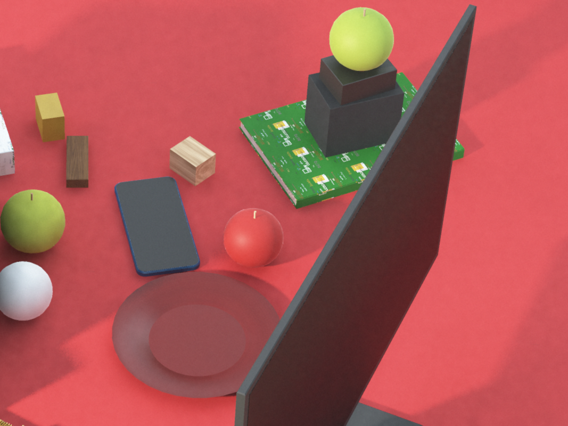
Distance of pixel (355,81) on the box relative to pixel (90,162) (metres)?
Roughly 0.34 metres.
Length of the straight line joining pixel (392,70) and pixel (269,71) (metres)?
Roughly 0.24 metres.
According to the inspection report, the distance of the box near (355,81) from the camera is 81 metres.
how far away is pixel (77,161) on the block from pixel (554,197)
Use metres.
Roughly 0.59 metres.
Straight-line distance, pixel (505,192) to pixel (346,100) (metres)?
Roughly 0.23 metres.
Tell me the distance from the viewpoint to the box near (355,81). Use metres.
It looks closer to 2.52 metres, so I'd double-check that 81 metres.
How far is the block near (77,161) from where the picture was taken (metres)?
Roughly 2.55 metres.
